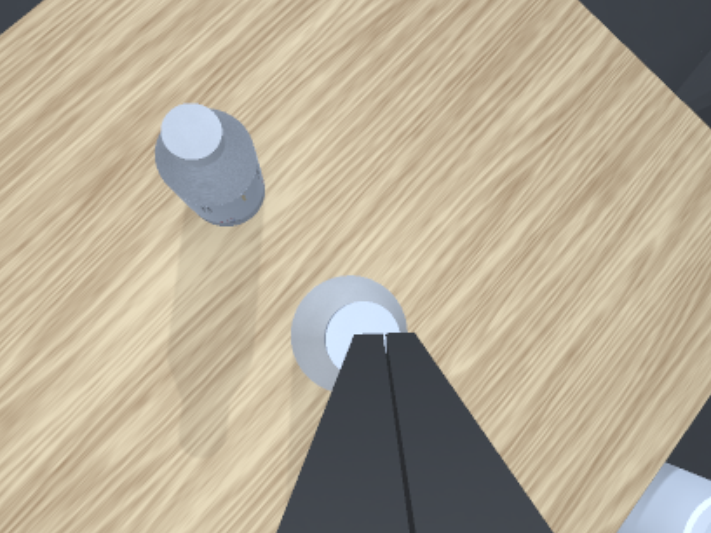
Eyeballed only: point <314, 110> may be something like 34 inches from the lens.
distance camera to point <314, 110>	15.5 inches.
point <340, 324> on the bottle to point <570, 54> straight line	14.3 inches.
